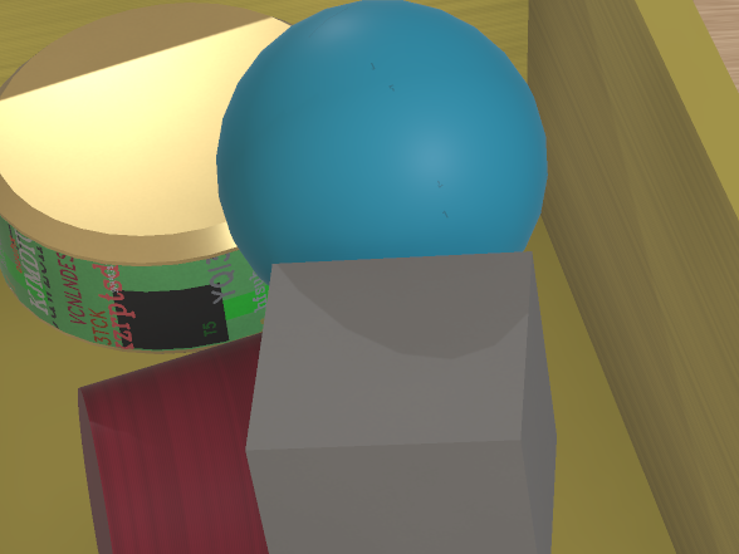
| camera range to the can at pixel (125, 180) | 68.9 centimeters. |
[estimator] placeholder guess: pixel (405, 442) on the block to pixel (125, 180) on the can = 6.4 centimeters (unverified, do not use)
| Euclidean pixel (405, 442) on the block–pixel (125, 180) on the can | 13.1 centimeters. |
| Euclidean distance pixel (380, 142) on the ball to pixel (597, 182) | 13.6 centimeters. |
